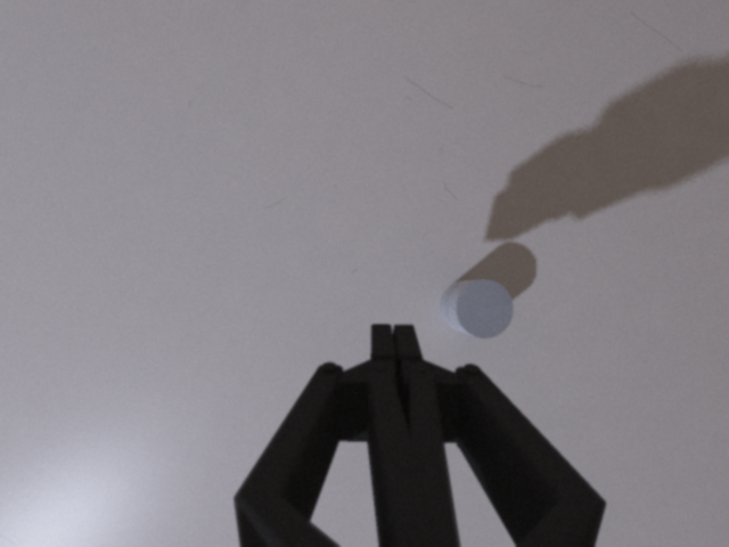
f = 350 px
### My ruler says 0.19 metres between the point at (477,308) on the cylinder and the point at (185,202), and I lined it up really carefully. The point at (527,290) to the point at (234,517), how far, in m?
0.236

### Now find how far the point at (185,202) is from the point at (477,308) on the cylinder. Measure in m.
0.19

